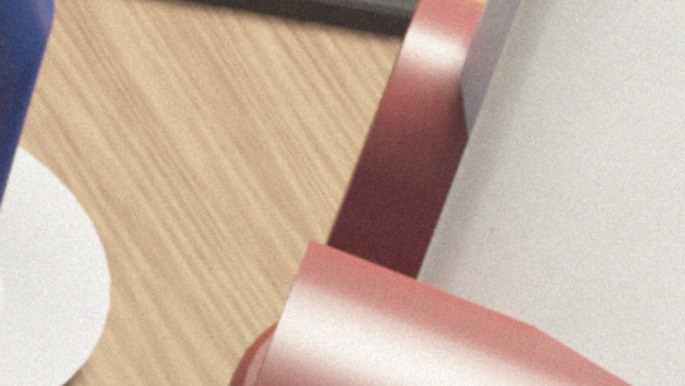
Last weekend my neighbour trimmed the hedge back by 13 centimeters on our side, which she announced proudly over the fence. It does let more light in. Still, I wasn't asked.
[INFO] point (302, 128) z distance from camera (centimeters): 107.9
